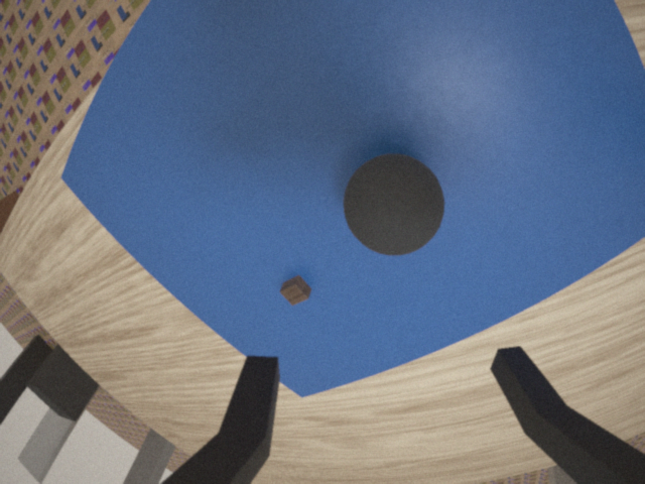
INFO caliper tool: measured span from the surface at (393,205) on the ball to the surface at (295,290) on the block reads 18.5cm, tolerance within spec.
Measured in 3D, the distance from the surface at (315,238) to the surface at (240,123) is 14.4cm.
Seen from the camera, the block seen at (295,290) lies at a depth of 37.4cm.
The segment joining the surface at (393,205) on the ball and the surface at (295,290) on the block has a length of 18.5cm.
